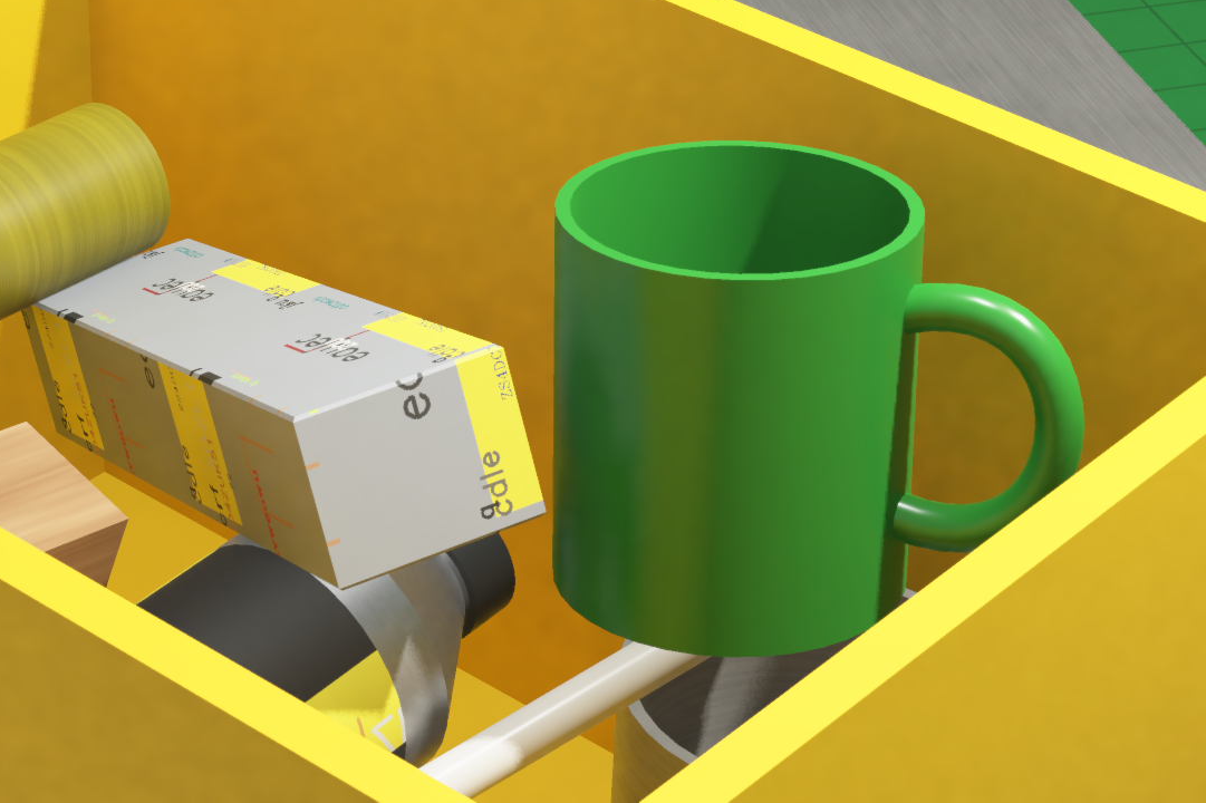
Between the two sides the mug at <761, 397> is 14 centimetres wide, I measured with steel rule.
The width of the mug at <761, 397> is 14 centimetres.
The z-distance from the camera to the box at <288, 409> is 96 centimetres.
